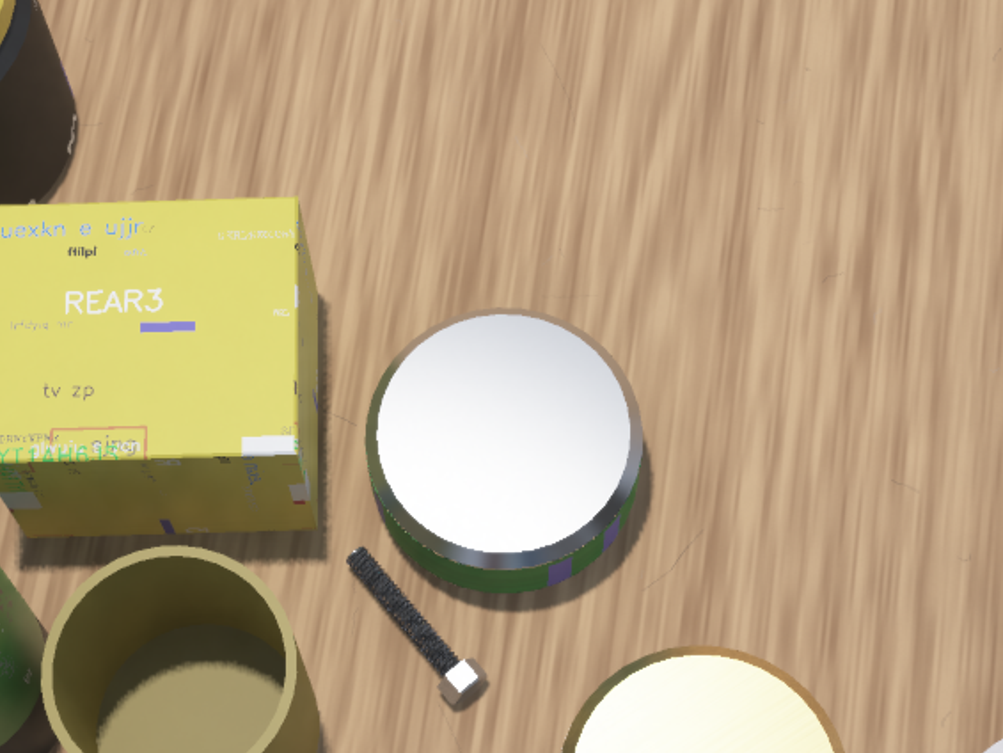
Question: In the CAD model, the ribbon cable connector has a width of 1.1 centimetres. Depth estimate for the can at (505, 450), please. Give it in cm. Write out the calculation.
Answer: Physical span ≈ 8.4 cm
Opposite edges: (366, 451), (641, 451)
Apparent span = 641 − 366 = 275 px
Focal length ≈ 2360 px
Depth = focal length × physical span ÷ apparent span = 2360 × 8.4 ÷ 275 = 72.1 cm
